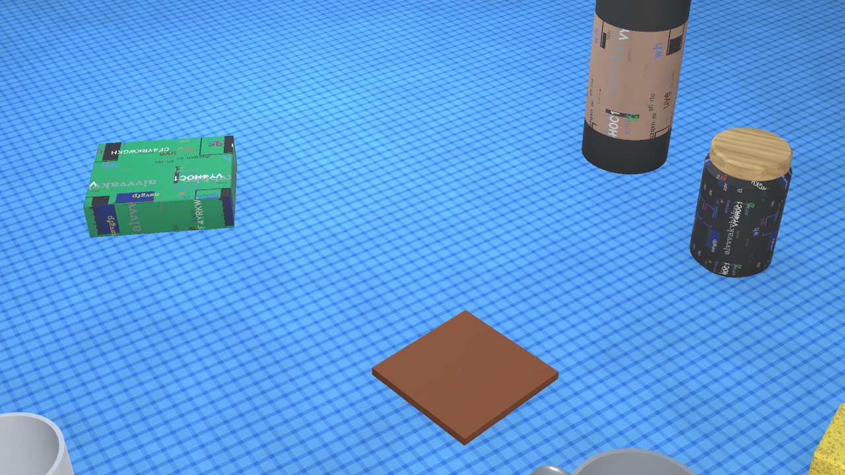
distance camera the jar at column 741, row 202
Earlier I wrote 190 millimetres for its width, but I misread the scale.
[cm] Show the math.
True size ≈ 7.0 cm
Edge pixels: (699, 192), (782, 212)
Size in the image = √((782 - 699)² + (212 - 192)²) = 85 px
Focal length ≈ 1060 px
Distance from the camera = focal length × true size / size in the image = 1060 × 7.0 / 85 = 87.3 cm
